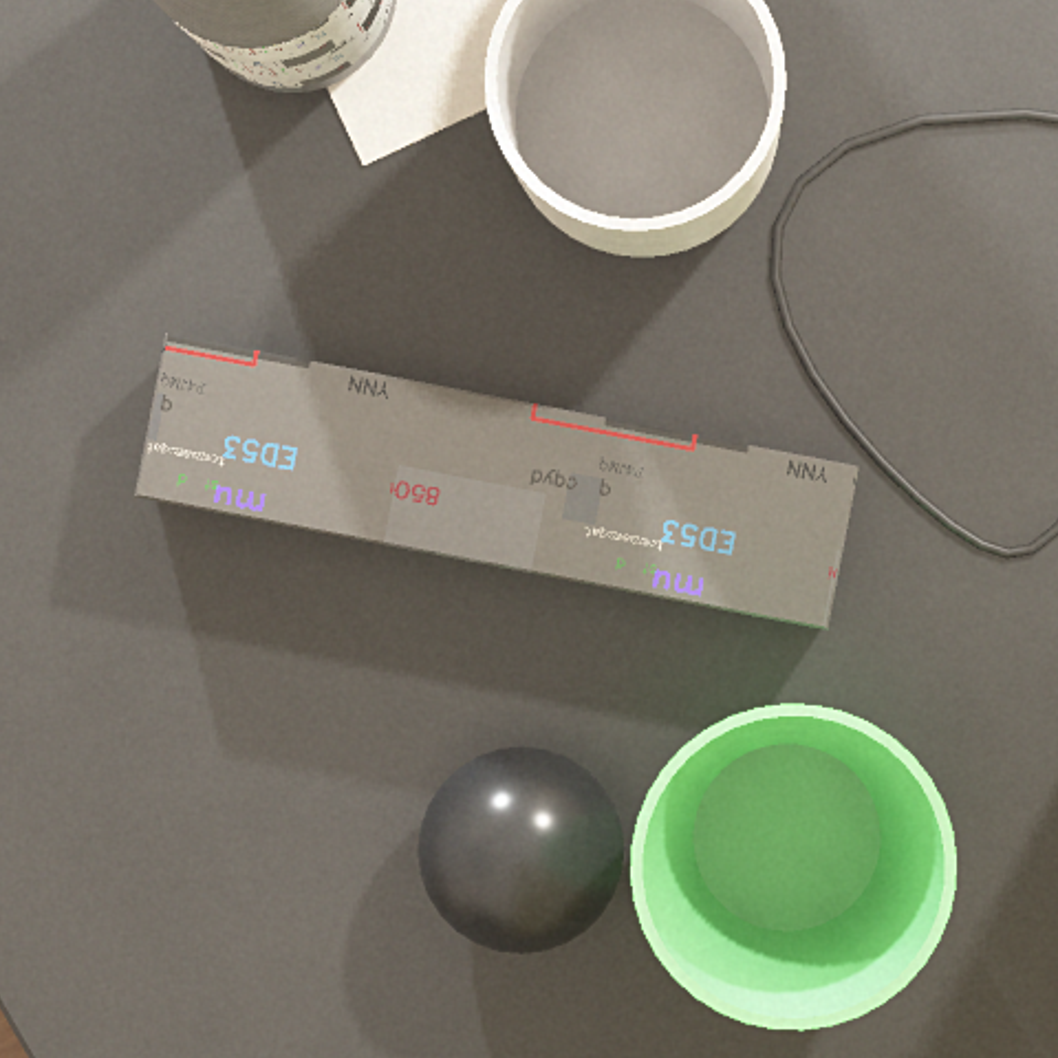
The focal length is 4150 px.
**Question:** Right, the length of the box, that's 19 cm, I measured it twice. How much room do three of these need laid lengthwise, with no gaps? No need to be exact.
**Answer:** 57 cm

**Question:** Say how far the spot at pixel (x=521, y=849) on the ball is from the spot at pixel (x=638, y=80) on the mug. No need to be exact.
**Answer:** Around 22 cm

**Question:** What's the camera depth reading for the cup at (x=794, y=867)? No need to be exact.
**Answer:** Around 116 cm

